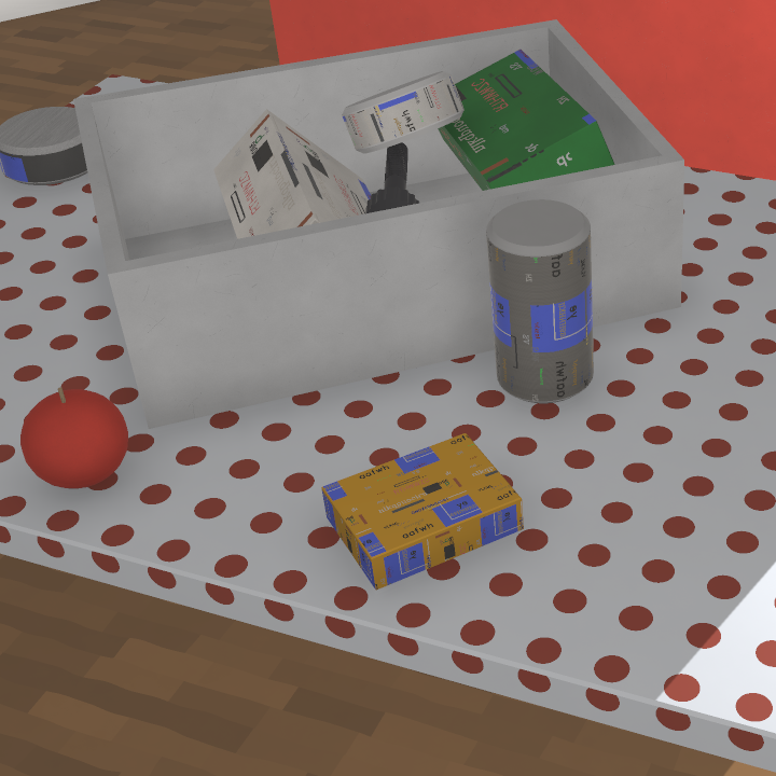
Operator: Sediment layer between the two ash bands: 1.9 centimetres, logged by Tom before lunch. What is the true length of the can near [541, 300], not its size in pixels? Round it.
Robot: 13 centimetres
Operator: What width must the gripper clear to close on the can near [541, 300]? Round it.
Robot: 6 centimetres
